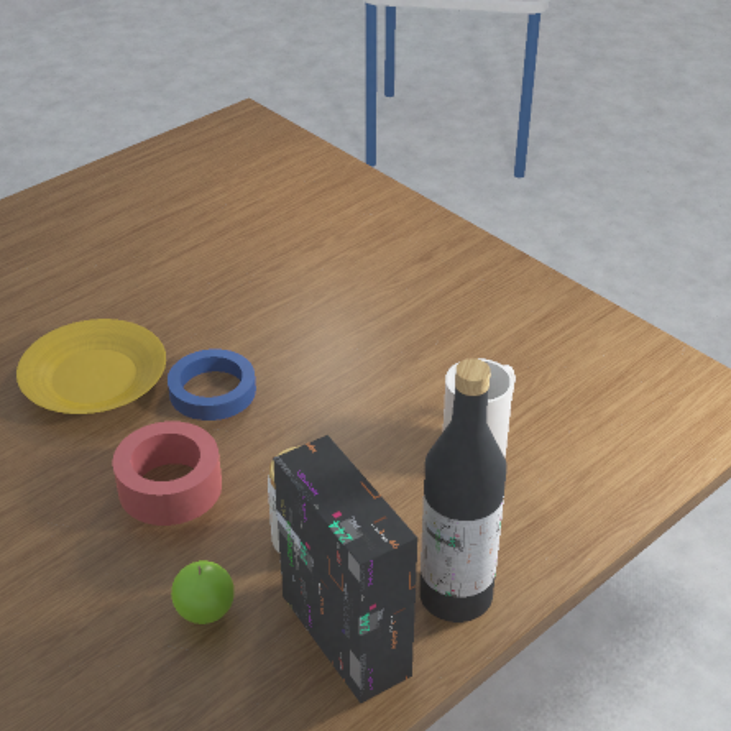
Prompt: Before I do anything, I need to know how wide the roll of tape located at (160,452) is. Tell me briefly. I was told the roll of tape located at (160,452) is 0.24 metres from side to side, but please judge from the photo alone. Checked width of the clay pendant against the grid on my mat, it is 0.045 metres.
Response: About 0.112 metres across.

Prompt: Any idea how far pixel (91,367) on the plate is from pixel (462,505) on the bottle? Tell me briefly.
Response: It comes to 0.609 metres.

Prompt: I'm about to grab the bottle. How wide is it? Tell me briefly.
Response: I'd put it at 0.073 metres.

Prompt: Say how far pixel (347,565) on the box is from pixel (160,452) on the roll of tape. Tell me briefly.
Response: It's about 0.406 metres.

